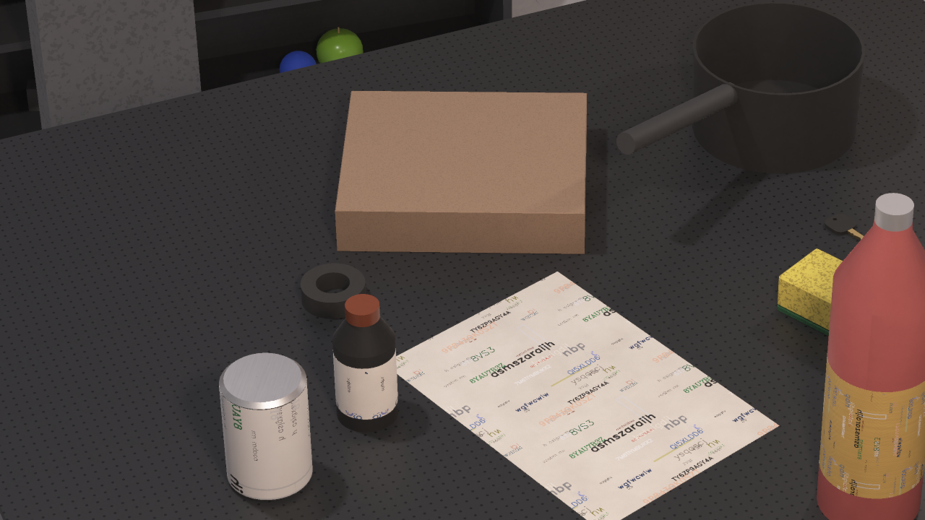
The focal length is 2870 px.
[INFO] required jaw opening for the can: 0.07 meters
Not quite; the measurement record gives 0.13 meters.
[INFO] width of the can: 0.13 meters
